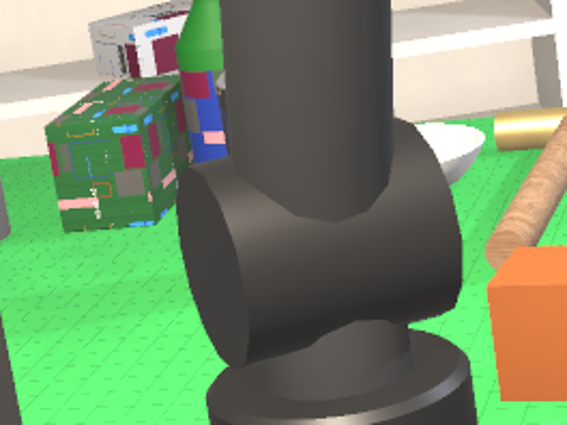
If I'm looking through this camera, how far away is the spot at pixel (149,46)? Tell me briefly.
Roughly 83.9in from the viewpoint.
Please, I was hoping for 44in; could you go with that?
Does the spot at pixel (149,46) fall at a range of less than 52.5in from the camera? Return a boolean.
false
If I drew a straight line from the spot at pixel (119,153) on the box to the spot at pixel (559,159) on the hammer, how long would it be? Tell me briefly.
Looks like 11.3in.
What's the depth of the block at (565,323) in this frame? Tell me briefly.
34.1in or so.
